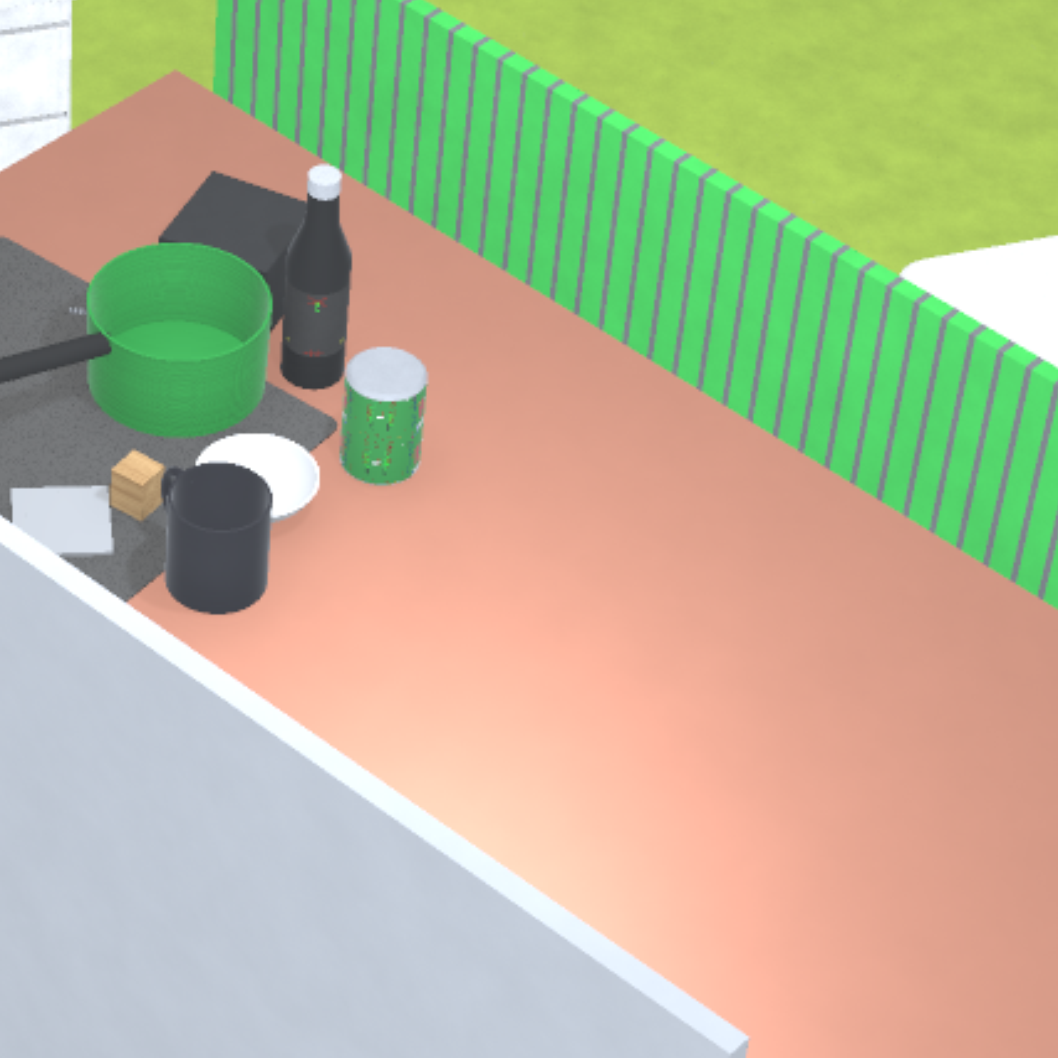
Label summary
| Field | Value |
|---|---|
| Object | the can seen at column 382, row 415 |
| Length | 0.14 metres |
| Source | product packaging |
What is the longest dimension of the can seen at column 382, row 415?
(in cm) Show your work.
True size ≈ 14.0 cm (from the question)
Answer: 14.0 cm
